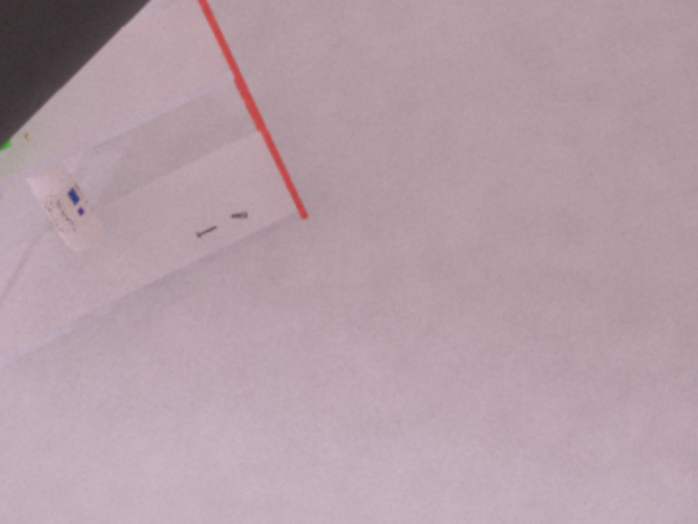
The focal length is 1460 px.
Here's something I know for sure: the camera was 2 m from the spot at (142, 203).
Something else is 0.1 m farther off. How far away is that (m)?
2.1 m.
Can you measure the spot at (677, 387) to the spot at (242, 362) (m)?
0.52 m.
